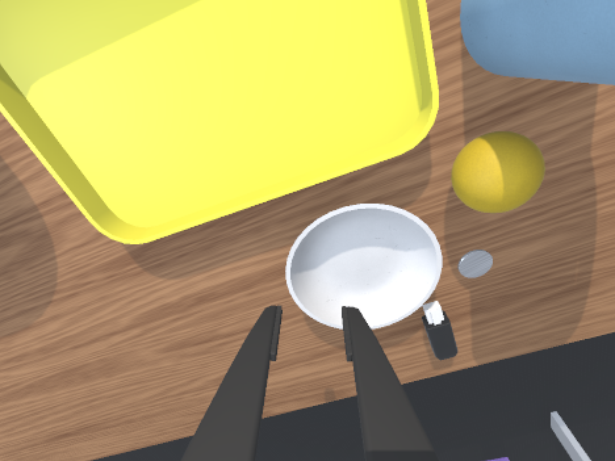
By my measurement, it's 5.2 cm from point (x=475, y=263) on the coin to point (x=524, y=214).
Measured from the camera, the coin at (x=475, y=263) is 25.6 cm away.
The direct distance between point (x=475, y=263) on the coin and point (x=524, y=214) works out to 5.2 cm.
